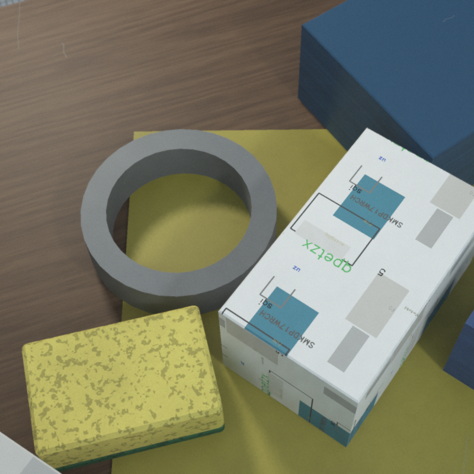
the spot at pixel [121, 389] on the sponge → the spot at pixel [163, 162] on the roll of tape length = 14 cm.
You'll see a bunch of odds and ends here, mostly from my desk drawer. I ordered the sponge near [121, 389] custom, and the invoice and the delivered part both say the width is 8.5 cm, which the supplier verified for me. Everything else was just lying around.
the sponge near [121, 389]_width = 8.5 cm.
